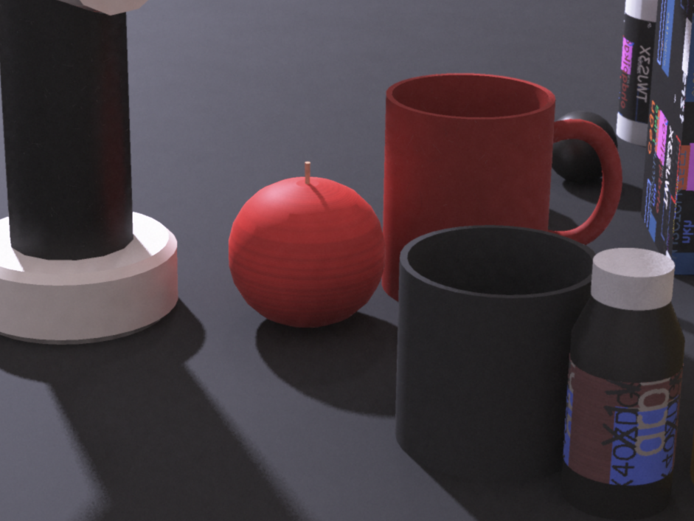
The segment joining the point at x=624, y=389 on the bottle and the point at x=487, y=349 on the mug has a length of 5.7 cm.
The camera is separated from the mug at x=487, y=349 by 64.9 cm.
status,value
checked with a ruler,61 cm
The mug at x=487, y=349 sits 61 cm from the camera.
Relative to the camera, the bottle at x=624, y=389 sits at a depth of 58.5 cm.
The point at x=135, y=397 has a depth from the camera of 69.1 cm.
